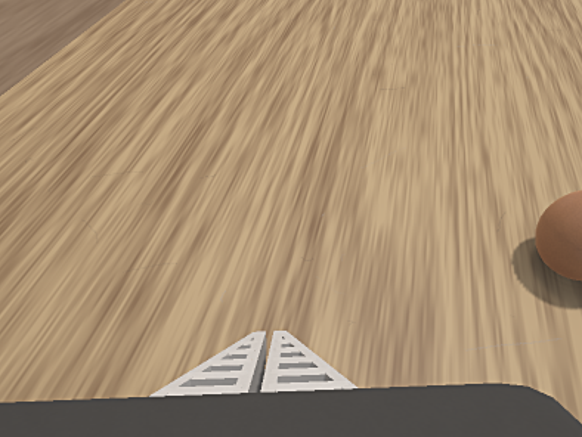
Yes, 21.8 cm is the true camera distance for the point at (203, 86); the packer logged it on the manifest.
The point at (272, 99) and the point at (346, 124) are 4.2 cm apart.
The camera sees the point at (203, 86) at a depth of 21.8 cm.
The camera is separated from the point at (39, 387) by 10.8 cm.
